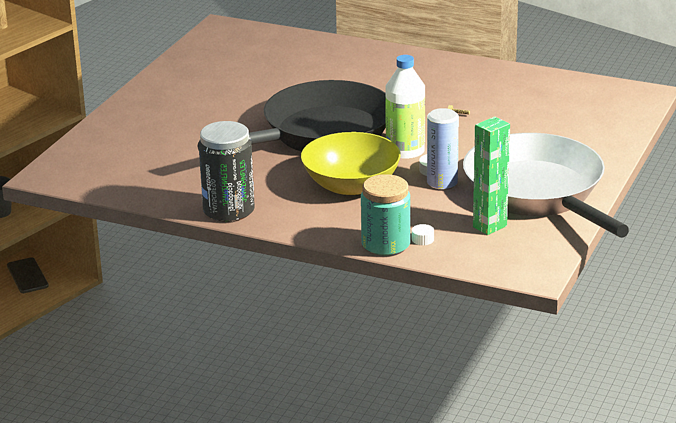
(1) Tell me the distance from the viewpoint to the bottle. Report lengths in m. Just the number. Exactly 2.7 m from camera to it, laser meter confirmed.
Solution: 2.7
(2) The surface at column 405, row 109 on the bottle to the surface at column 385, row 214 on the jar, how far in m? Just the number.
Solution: 0.3
